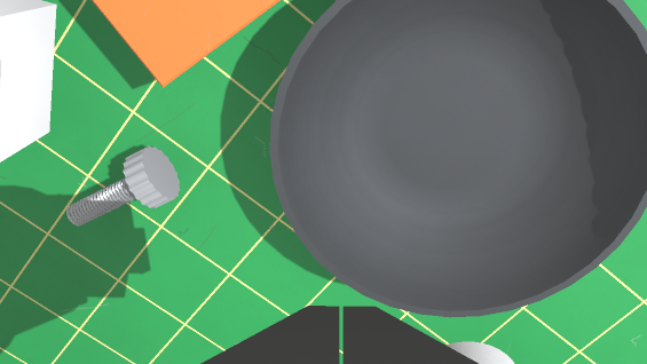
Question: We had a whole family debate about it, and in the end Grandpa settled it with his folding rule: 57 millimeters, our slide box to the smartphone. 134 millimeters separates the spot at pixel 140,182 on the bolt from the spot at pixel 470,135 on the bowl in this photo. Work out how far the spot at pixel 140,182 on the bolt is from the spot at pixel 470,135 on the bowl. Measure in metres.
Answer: You said it's 0.134 m.

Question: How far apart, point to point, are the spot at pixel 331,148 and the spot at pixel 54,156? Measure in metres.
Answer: 0.124 m

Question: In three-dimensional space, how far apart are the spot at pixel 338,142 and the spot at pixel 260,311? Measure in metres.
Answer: Straight line: 0.1 m.

